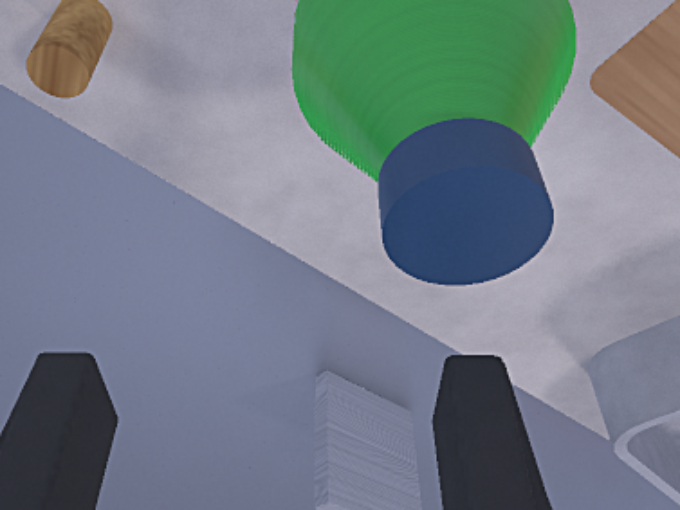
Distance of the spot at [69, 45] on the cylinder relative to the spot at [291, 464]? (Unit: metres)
Roughly 2.014m.
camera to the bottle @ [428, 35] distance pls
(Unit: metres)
Somewhere near 0.125m.
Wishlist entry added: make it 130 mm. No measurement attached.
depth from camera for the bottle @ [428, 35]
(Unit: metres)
Maybe 0.125m.
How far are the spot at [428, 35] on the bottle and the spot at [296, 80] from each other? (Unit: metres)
It's about 0.038m.
